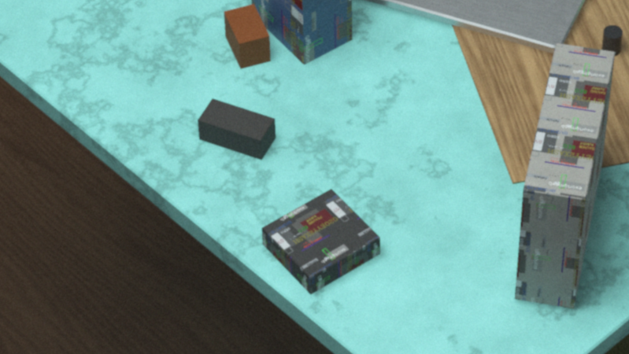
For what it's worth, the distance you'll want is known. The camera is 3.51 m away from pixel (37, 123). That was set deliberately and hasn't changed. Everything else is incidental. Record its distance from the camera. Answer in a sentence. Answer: Measured from the camera, pixel (37, 123) is 3.51 m away.
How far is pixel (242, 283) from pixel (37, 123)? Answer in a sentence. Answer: A string stretched from pixel (242, 283) to pixel (37, 123) would measure 0.46 m.
